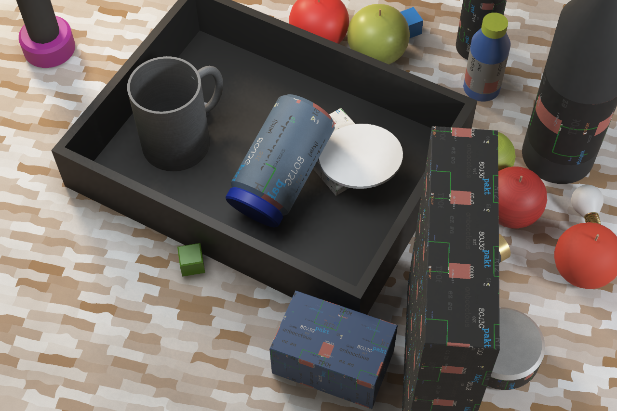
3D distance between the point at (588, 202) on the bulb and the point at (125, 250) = 539 millimeters
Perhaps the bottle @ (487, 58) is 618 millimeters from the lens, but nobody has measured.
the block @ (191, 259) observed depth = 1151 millimeters
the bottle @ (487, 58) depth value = 1234 millimeters
